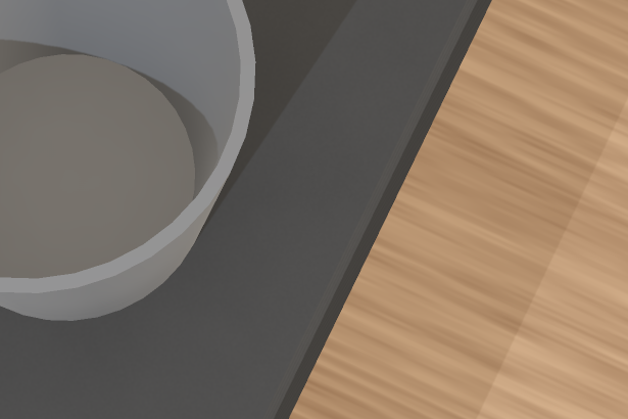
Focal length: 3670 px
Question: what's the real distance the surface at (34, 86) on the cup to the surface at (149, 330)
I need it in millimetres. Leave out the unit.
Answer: 61

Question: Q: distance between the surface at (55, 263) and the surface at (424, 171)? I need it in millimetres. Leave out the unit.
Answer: 830

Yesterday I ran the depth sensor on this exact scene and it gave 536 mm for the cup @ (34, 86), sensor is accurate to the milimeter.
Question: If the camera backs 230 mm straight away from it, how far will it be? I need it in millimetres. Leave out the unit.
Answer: 766

